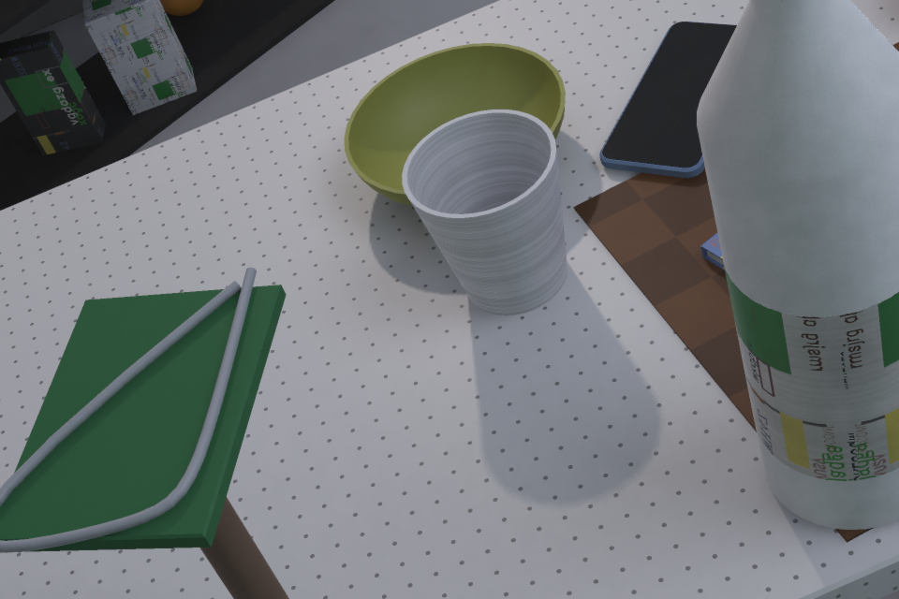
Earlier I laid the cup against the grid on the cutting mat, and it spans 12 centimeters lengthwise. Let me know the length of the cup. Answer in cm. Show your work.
Actual size = 12.0 cm, as given
No estimate is needed, so the answer is 12.0 cm.
